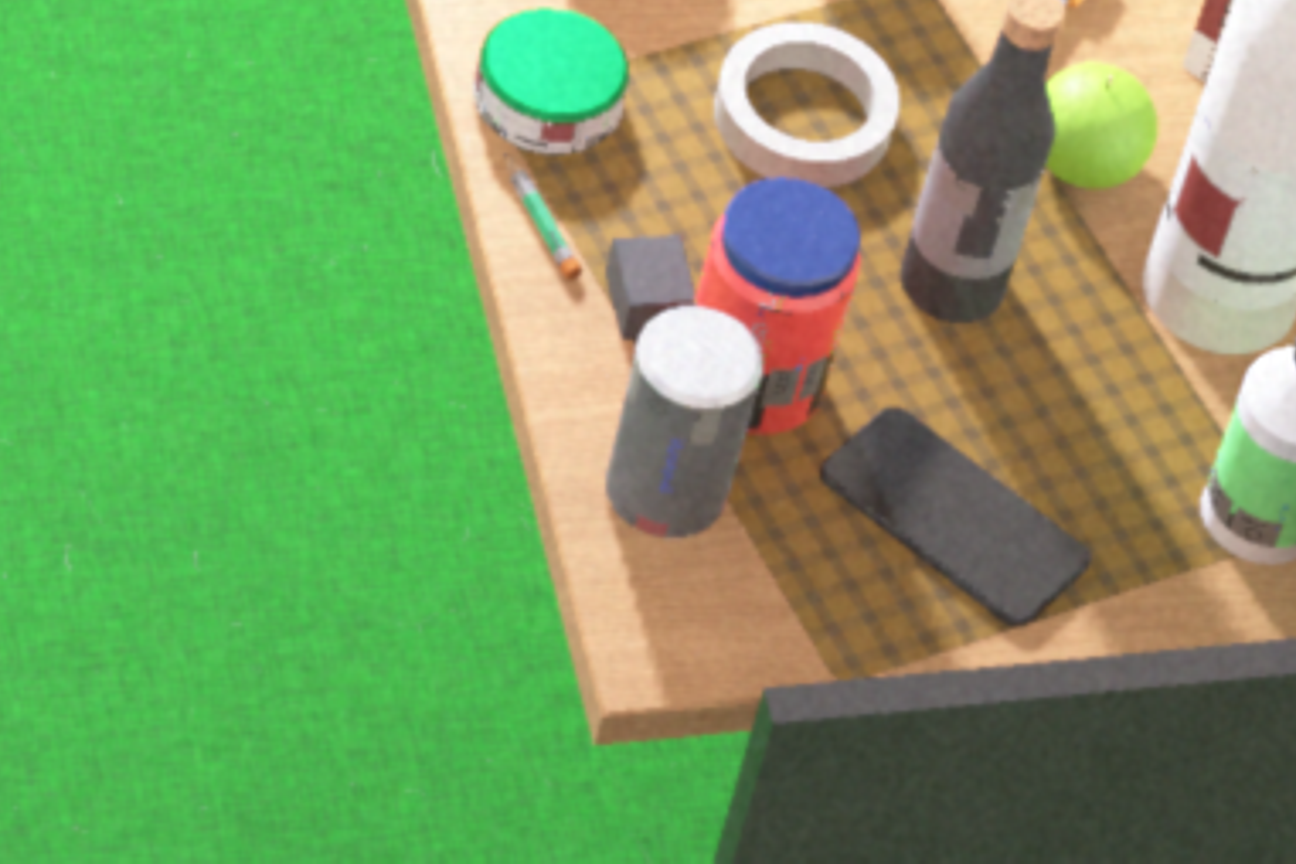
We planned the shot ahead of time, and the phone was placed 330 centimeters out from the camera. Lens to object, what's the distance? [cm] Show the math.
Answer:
Distance from the camera ≈ 330.0 cm (from the question)
No estimate is needed, so the answer is 330.0 cm.
